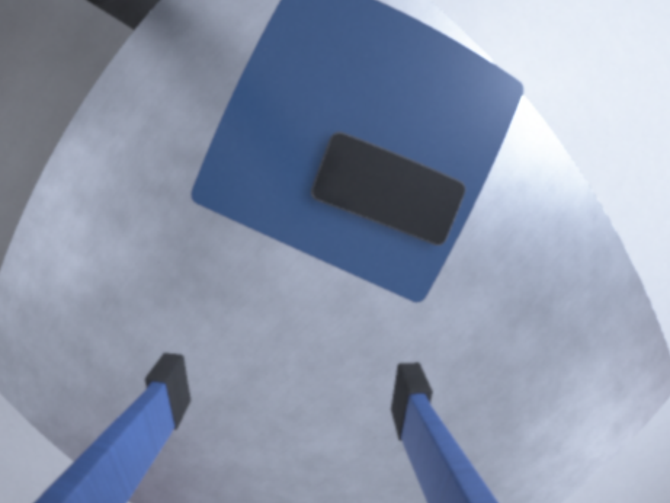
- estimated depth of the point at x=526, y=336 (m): 0.426
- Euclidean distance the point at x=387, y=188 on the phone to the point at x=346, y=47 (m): 0.153
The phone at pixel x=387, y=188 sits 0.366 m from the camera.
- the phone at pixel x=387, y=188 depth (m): 0.366
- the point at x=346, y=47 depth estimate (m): 0.337
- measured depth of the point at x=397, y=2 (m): 0.326
